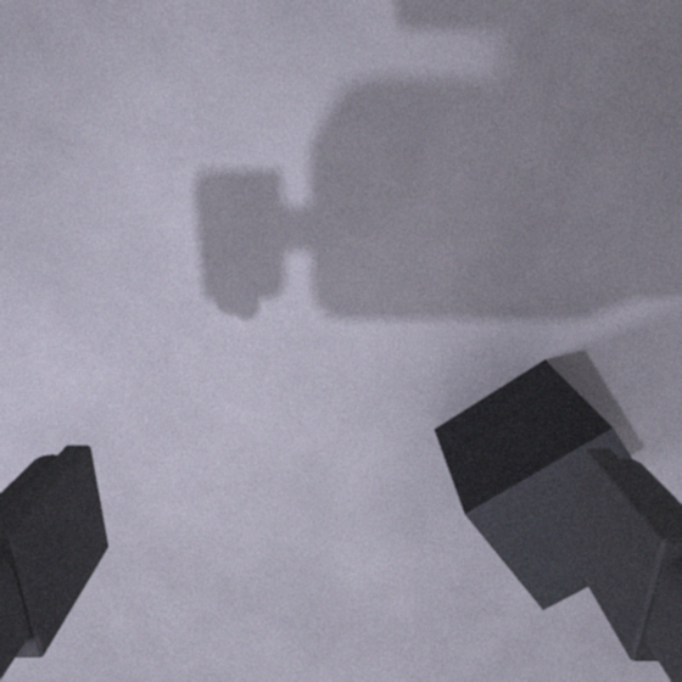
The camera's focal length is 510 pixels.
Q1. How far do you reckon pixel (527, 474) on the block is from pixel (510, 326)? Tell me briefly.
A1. Roughly 6.8 cm in a straight line.

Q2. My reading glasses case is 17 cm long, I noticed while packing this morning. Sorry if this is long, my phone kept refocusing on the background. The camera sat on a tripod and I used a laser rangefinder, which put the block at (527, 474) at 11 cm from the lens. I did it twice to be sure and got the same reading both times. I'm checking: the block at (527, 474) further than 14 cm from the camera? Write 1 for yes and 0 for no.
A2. 0

